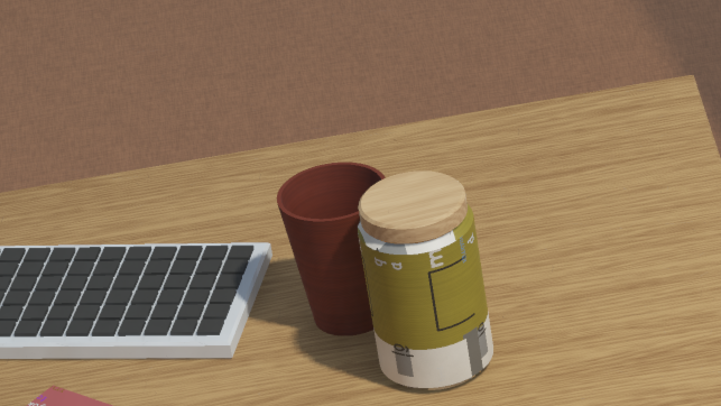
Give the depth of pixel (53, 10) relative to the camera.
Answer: Approximately 5.5 m
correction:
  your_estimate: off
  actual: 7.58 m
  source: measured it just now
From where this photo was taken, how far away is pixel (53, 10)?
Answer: 7.58 m
